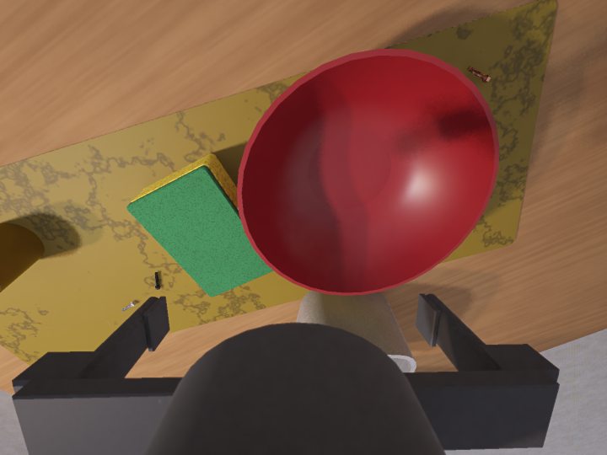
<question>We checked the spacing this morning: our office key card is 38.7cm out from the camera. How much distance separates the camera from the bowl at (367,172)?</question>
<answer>23.7cm</answer>
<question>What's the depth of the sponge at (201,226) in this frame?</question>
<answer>21.5cm</answer>
